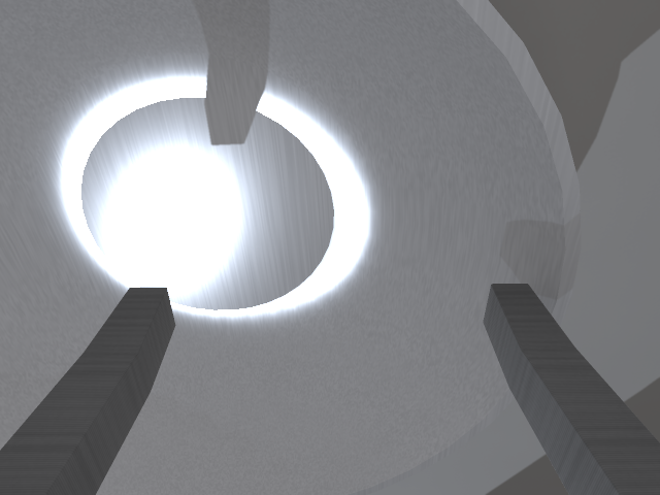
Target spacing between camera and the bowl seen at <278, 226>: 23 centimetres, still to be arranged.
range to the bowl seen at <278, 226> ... 14 centimetres
